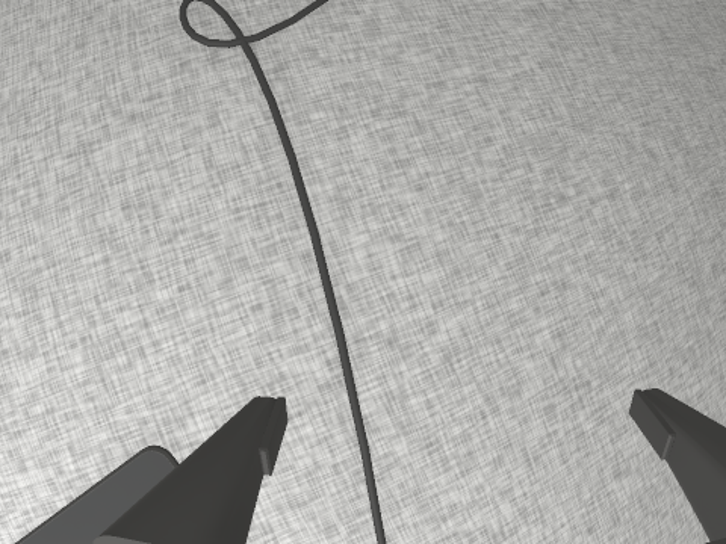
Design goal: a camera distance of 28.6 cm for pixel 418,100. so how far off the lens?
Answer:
28.2 cm
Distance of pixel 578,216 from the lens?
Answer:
29.4 cm
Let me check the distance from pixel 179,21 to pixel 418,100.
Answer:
15.3 cm
